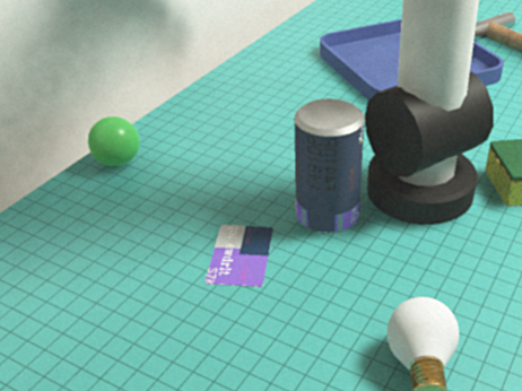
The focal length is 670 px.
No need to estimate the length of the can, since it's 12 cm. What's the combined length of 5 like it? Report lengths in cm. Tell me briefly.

That would be 60 cm.

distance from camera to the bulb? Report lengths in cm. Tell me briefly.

The range from the camera to the bulb is 45.9 cm.

